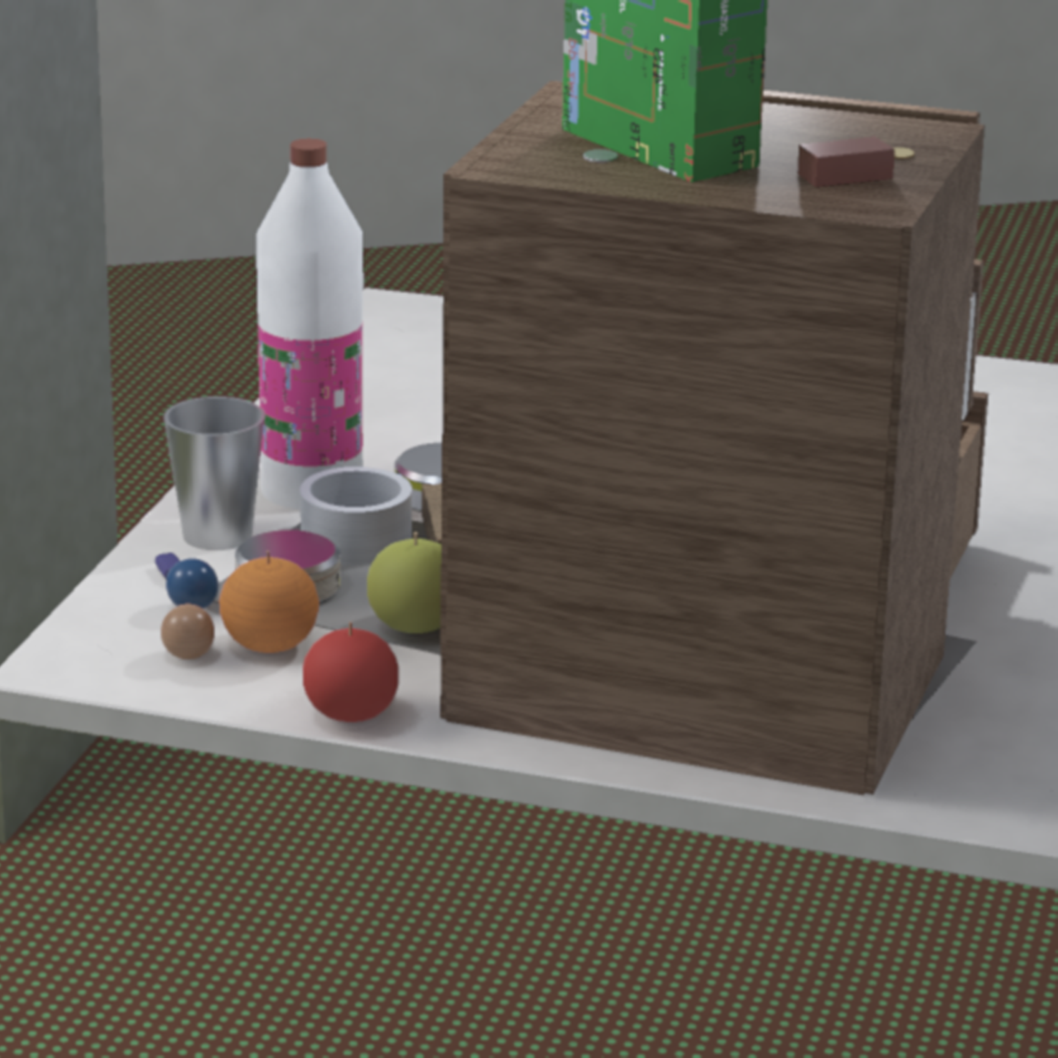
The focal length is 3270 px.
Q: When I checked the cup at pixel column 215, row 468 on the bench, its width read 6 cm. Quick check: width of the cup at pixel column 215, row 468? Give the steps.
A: Real size ≈ 6.0 cm (your figure)
So the width is 6.0 cm.
